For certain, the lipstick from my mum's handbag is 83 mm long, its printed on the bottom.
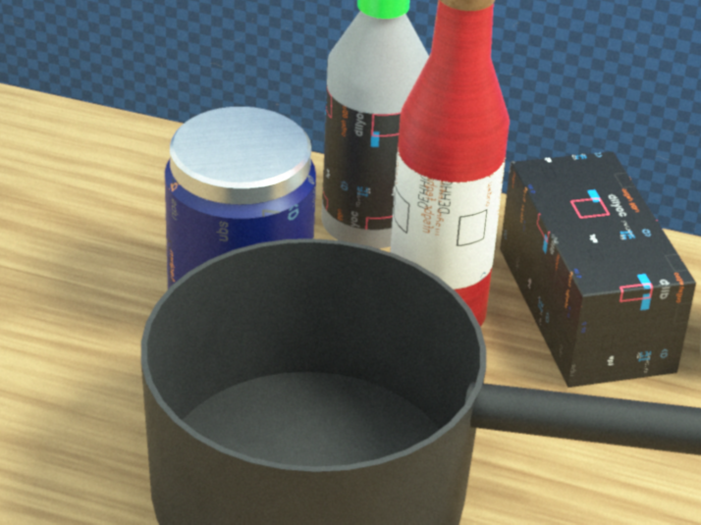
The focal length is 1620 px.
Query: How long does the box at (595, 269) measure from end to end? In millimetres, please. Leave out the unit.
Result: 146
